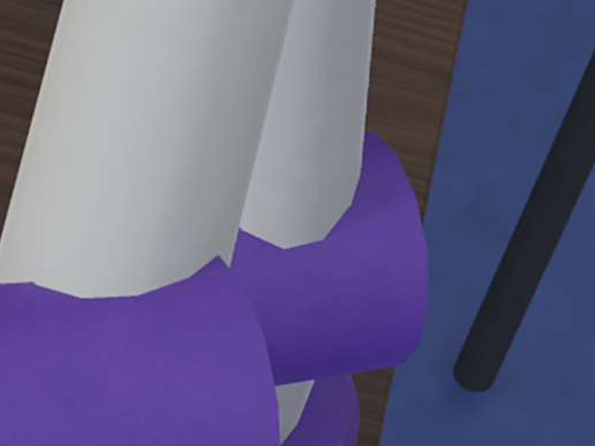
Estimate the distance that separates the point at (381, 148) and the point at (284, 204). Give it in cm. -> 5 centimeters
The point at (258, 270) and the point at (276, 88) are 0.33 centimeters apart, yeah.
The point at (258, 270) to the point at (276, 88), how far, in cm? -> Roughly 5.8 centimeters. The 0.33 centimeters figure must have the wrong number or unit.
